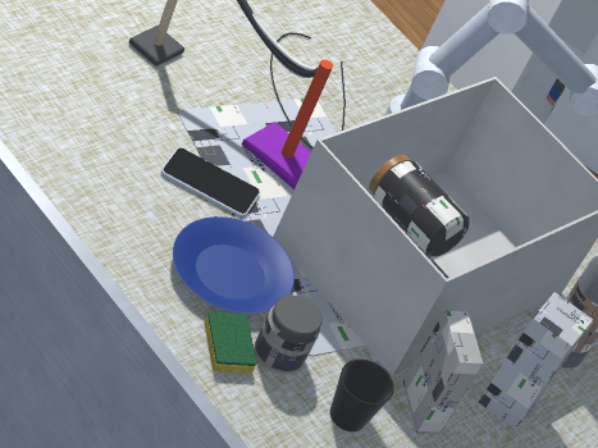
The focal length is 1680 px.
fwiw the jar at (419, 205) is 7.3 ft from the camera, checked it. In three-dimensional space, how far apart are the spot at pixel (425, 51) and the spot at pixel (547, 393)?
1.8 ft

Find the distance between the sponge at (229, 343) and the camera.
7.1 ft

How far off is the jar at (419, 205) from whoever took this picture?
7.3 ft

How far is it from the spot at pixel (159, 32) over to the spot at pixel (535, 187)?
2 ft

